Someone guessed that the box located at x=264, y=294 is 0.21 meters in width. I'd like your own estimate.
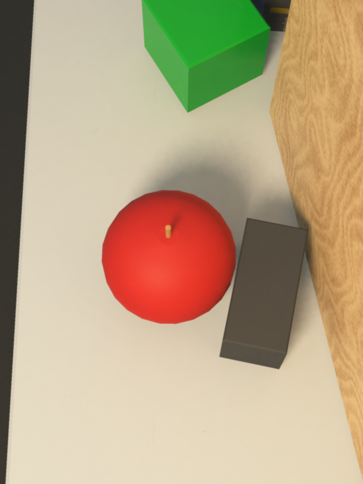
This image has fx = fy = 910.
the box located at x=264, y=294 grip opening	0.03 meters
